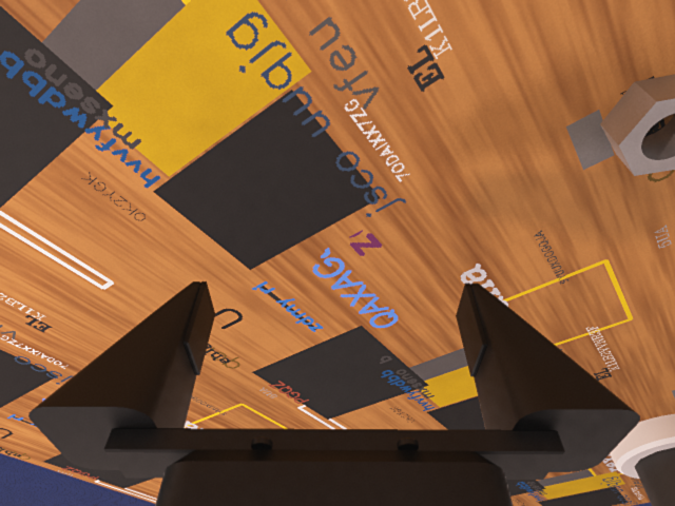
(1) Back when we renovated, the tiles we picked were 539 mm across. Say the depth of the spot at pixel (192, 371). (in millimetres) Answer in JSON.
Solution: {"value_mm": 138}
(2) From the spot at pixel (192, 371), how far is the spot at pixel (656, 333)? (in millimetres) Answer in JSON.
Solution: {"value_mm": 287}
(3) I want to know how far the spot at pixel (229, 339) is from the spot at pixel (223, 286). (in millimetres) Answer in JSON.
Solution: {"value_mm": 52}
